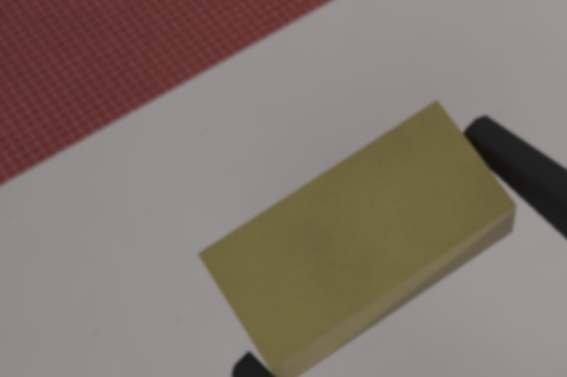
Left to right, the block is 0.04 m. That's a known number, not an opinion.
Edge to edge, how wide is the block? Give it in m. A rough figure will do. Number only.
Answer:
0.04
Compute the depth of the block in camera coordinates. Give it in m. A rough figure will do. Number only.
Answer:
0.28
